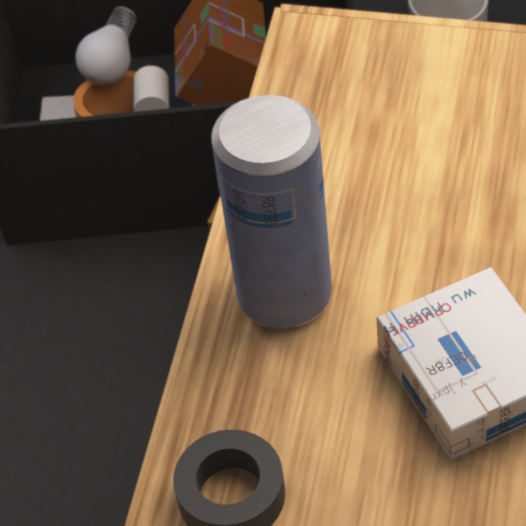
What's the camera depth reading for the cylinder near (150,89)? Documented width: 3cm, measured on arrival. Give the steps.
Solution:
Real size ≈ 3.0 cm (your figure)
Endpoints: (134, 88), (168, 88)
Size in the image = 168 − 134 = 34 px
Focal length ≈ 1580 px
Distance = focal length × real size / size in the image = 1580 × 3.0 / 34 = 139.4 cm
